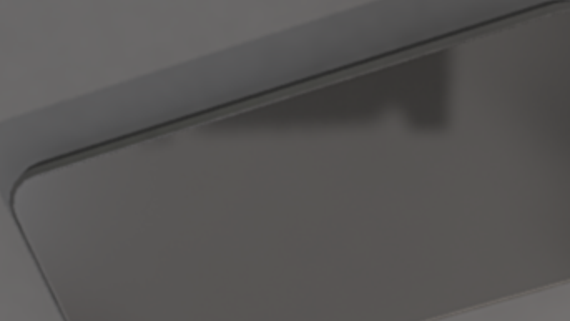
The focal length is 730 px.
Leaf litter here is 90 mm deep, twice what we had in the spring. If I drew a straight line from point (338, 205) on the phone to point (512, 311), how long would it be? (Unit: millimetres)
It's about 61 mm.
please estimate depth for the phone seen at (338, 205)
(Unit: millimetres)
The phone seen at (338, 205) sits about 179 mm away.
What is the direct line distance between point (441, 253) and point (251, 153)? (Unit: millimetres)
I'd say 54 mm.
